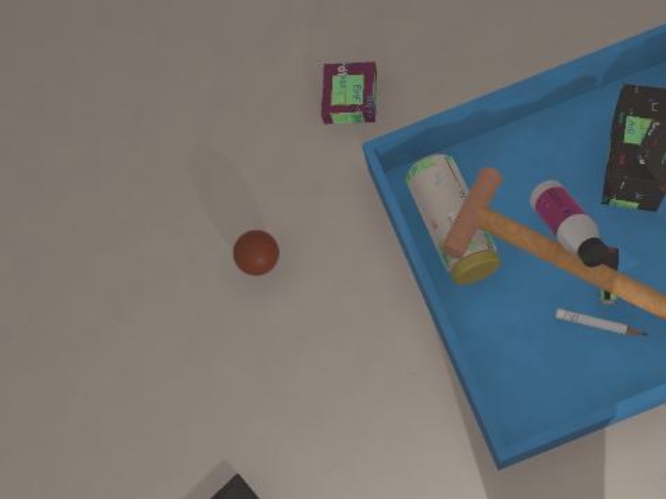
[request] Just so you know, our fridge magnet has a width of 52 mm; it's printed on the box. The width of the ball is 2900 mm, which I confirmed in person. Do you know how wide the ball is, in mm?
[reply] 2900 mm can't be right. It looks like about 55 mm.
